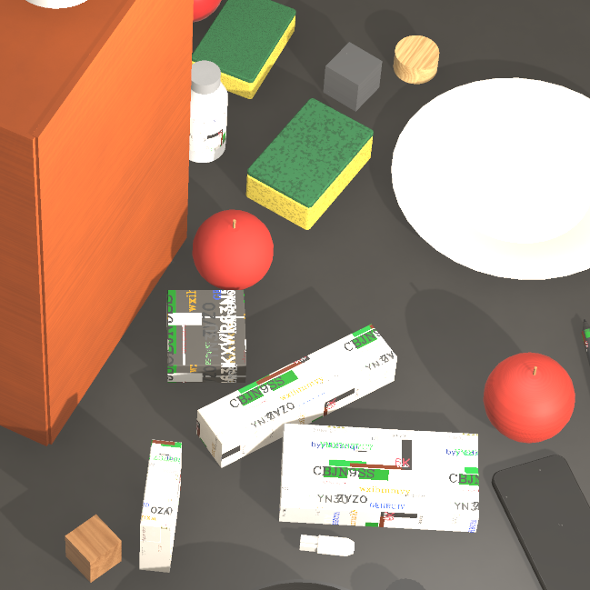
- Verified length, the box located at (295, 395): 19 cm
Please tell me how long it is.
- It's 19 cm long.
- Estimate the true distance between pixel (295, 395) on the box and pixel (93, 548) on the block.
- 24 cm
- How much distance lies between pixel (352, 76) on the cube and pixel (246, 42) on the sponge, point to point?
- Straight line: 11 cm.
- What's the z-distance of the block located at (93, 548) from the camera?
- It's 233 cm away.
